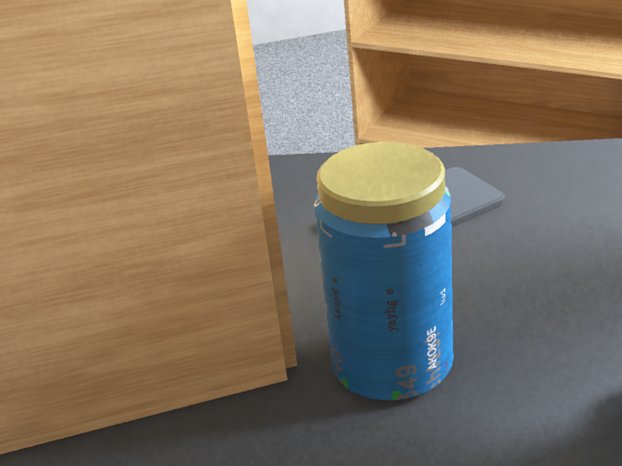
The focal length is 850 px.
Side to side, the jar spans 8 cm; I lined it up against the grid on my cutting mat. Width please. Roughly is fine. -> 8 cm
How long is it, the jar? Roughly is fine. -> ~17 cm
